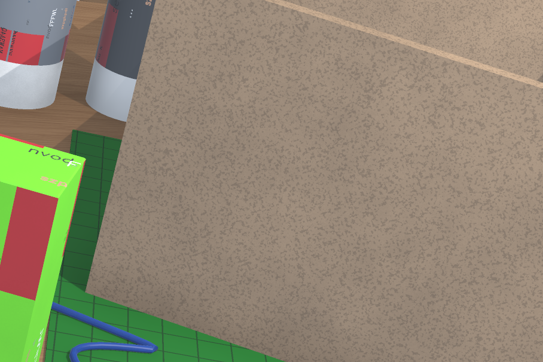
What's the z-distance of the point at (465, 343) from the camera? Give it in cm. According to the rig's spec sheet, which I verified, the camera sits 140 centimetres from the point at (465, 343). 140 centimetres
